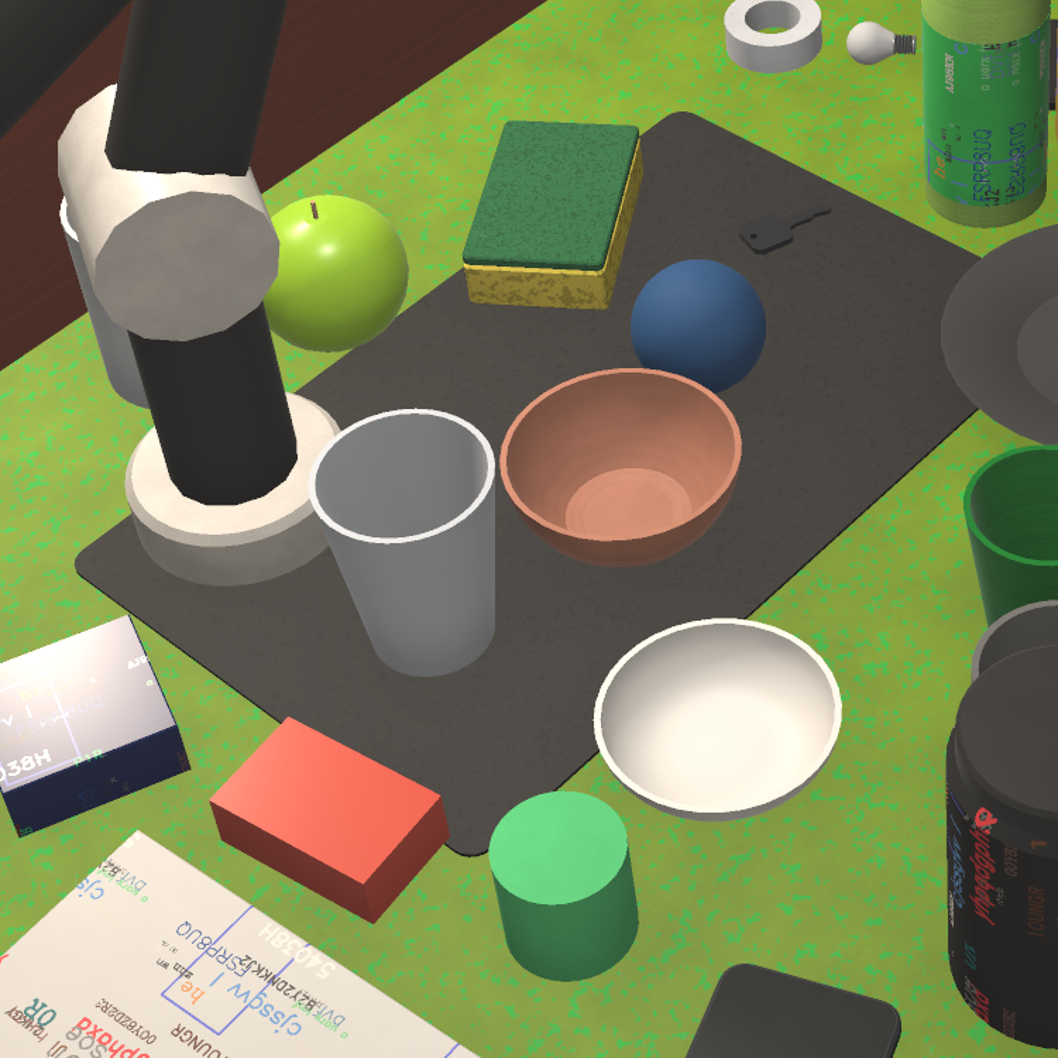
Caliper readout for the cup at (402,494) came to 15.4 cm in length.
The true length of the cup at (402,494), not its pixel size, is 15.4 cm.
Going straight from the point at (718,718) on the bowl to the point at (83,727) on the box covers 35.7 cm.
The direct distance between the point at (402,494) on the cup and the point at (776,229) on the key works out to 38.1 cm.
